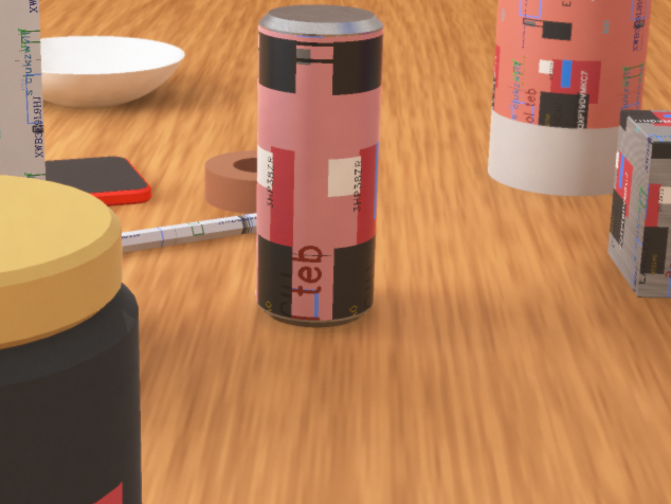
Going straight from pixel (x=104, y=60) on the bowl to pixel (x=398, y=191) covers 34.3 centimeters.
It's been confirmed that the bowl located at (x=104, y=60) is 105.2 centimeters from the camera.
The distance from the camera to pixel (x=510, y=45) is 80.4 centimeters.
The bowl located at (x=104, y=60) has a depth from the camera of 105.2 centimeters.
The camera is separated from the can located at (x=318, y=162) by 58.7 centimeters.
